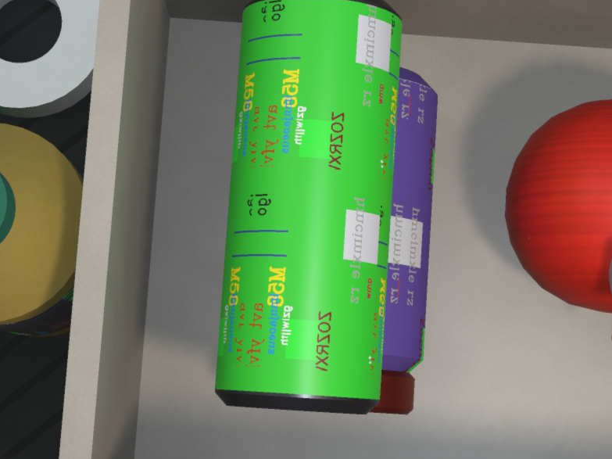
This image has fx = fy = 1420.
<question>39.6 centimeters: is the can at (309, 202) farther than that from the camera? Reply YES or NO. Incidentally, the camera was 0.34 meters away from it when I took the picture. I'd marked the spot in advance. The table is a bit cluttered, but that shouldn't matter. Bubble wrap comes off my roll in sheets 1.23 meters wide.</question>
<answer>NO.</answer>
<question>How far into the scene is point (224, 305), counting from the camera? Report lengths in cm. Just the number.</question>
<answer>35</answer>
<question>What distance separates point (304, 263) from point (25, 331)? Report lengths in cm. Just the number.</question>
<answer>10.1</answer>
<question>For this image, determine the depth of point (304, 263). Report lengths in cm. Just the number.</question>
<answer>33.8</answer>
